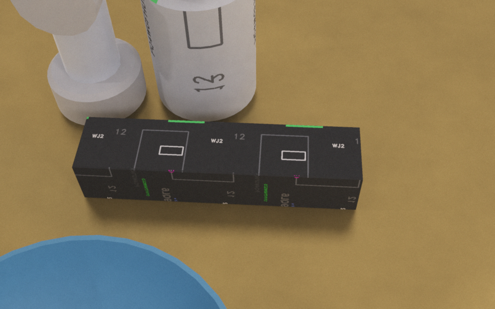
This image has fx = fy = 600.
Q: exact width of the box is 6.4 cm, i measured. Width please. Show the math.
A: Real size = 6.4 cm, as given
So the width is 6.4 cm.
